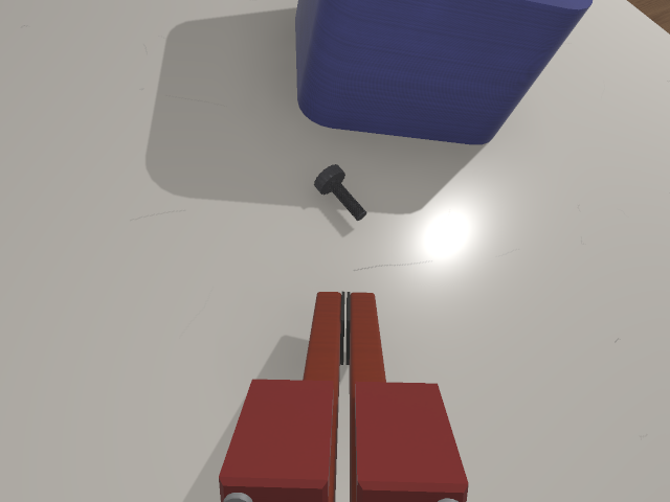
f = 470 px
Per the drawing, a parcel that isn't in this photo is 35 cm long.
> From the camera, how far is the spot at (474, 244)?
It's about 22.2 cm away.
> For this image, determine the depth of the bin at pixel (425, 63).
That's 20.6 cm.
